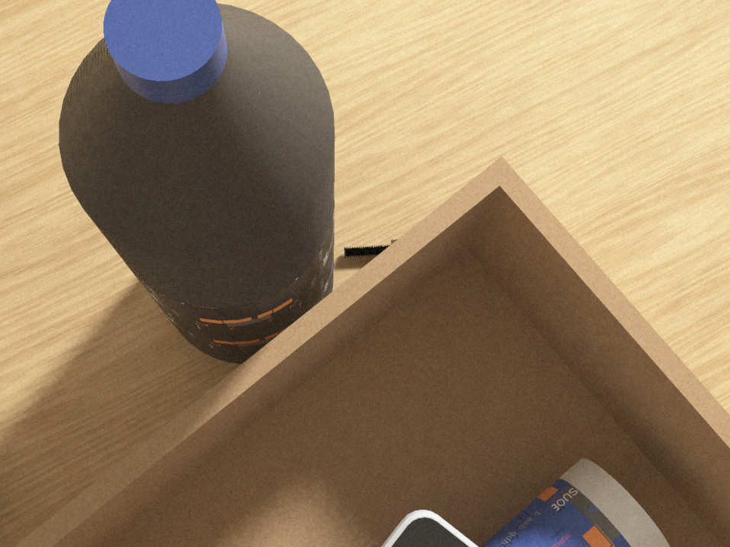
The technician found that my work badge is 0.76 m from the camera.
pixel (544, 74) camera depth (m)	0.629
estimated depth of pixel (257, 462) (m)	0.577
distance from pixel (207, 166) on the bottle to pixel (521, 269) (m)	0.245
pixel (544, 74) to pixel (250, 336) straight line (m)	0.233
